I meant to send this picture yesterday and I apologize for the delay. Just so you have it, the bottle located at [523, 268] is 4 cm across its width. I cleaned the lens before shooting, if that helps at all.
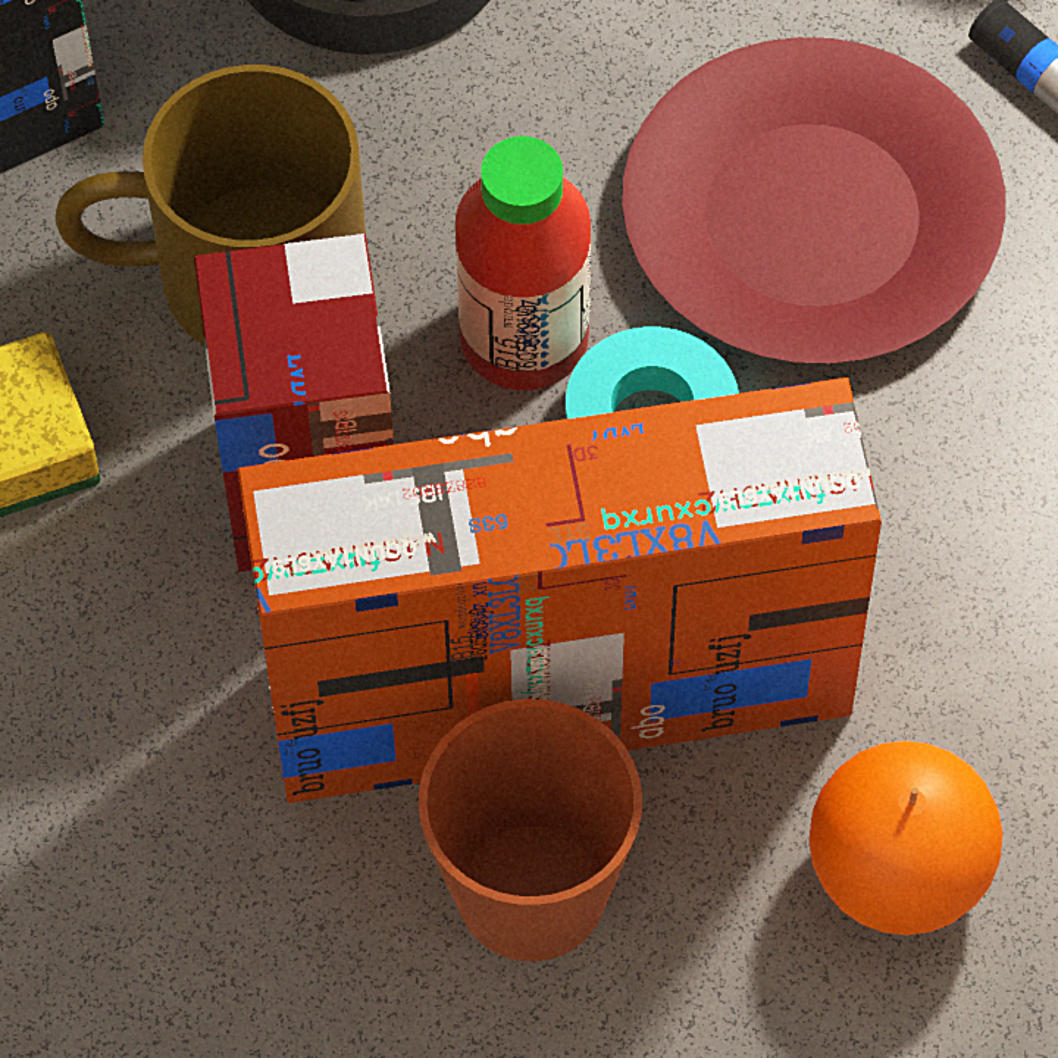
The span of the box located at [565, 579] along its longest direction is 17 cm.
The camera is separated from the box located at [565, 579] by 109 cm.
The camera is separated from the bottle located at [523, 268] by 119 cm.
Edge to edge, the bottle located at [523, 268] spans 4 cm.
